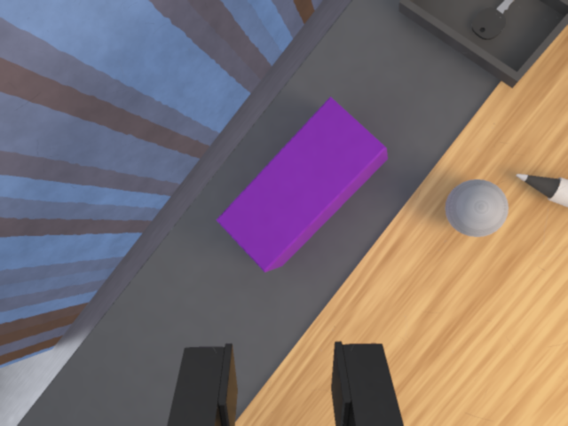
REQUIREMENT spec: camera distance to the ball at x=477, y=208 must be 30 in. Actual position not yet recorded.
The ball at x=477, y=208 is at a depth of 11.7 in.
